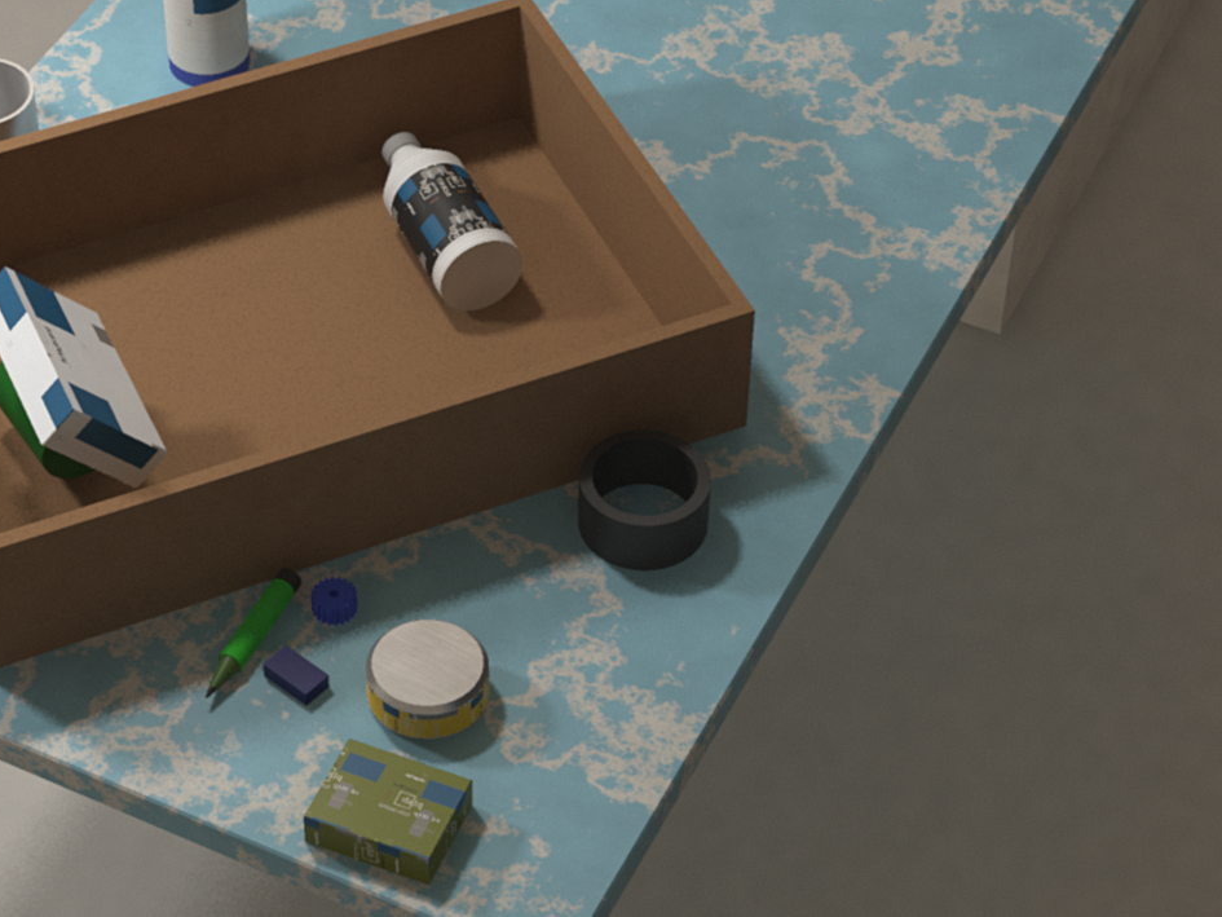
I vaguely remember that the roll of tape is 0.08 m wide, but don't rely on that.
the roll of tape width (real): 0.09 m
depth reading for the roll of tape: 2.5 m
